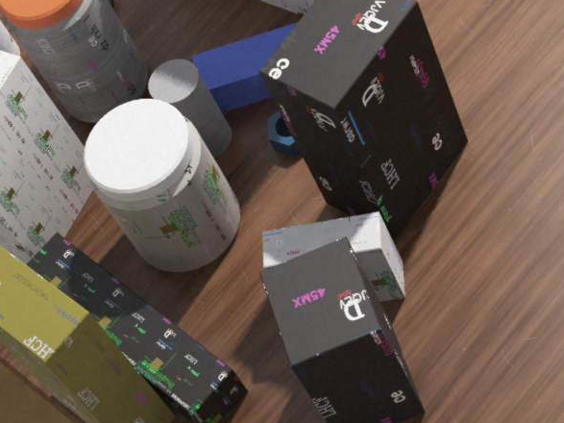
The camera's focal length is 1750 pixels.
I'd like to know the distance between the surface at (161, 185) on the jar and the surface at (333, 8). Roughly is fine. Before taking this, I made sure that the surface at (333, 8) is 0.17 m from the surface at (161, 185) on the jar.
0.17 m.
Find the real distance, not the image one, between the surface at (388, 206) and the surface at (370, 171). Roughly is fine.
0.05 m.
